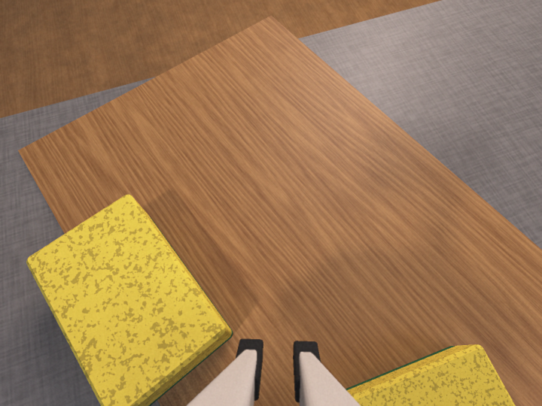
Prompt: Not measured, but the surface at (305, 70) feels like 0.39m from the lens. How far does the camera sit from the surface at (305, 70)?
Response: I'd estimate 0.288m.

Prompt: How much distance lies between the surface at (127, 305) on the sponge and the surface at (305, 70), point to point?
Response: It's about 0.227m.

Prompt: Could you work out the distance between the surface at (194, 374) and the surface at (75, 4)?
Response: Around 1.654m.

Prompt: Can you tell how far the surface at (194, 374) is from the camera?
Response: It's about 0.192m away.

